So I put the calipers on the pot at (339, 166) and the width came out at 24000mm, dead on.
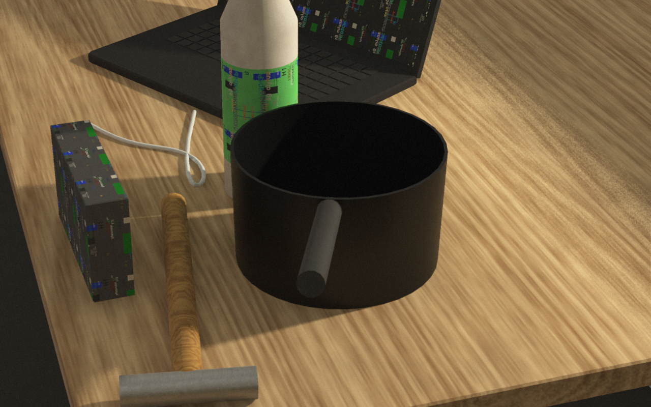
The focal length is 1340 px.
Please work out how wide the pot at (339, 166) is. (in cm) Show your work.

24000mm can't be right, so I'll go by the picture.
Depth ~ 122.5 cm
Edge pixels: (233, 204), (442, 204)
Span in the image = 442 - 233 = 209 px
Physical span = depth * span in the image / focal length = 122.5 * 209 / 1340 = 19.1 cm
